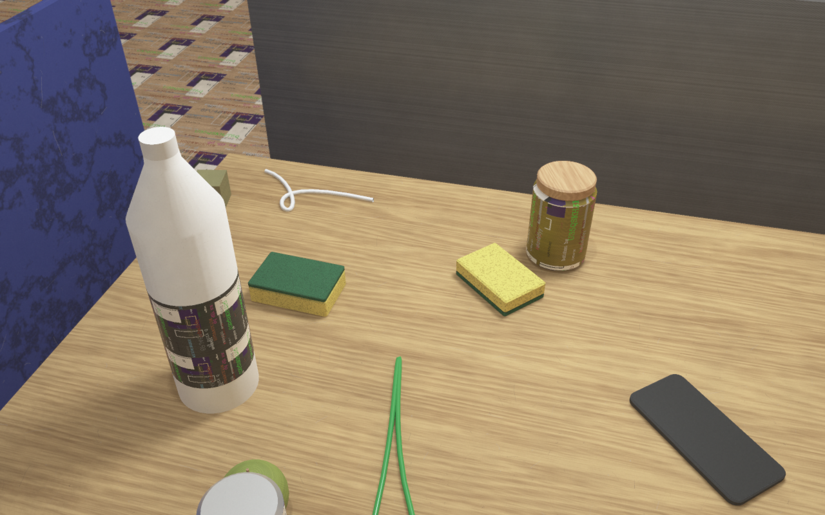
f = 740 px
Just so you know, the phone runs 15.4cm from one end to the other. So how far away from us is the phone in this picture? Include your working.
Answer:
Physical size ≈ 15.4 cm (your figure)
Opposite edges: (653, 383), (762, 492)
Size in the image = √((762 - 653)² + (492 - 383)²) = 154 px
Distance from the camera = focal length × physical size / size in the image = 740 × 15.4 / 154 = 74.0 cm
